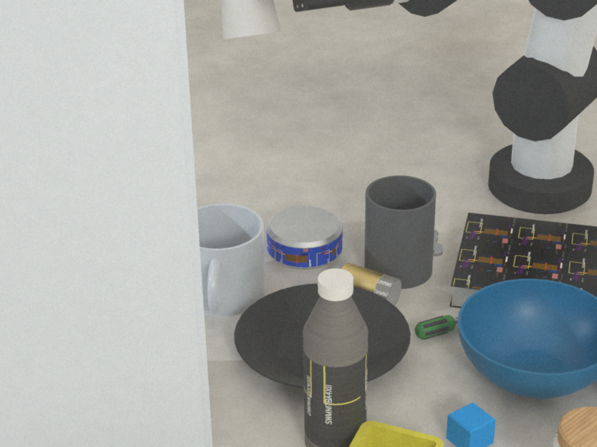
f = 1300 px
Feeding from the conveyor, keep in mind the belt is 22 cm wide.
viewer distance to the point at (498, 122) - 172 cm
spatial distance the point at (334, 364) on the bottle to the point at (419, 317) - 26 cm
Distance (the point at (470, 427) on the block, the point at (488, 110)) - 69 cm
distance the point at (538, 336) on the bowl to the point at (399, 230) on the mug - 18 cm
